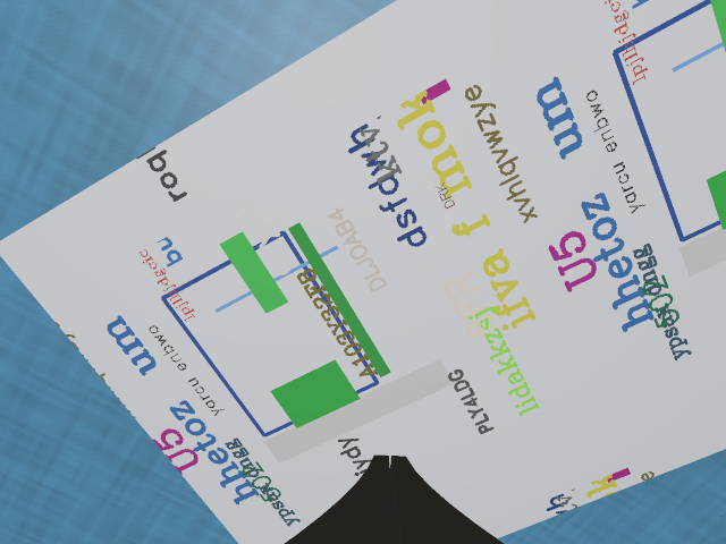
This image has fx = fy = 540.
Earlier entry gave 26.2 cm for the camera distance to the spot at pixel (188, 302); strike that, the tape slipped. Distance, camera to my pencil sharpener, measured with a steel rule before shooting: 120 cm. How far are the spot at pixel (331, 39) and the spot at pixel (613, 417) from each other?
Roughly 17.6 cm.
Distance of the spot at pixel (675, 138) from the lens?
Close to 17.5 cm.
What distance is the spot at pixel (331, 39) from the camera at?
The spot at pixel (331, 39) sits about 16.6 cm away.
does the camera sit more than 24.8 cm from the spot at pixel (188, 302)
No
